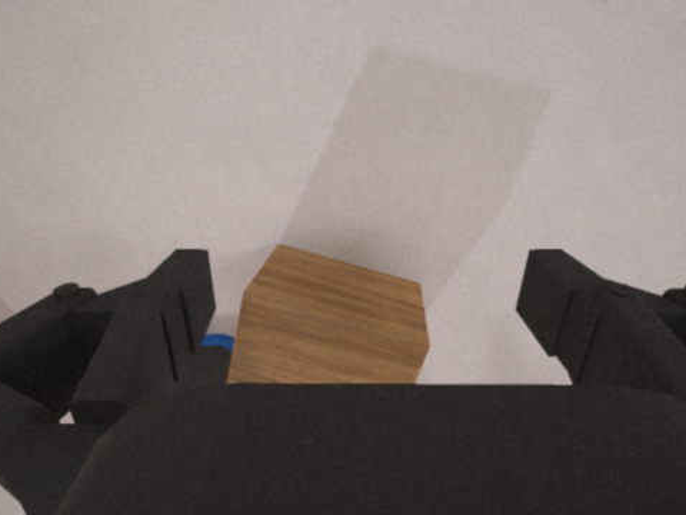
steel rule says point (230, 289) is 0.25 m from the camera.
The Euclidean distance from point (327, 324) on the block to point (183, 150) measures 0.12 m.
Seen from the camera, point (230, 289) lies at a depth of 0.25 m.
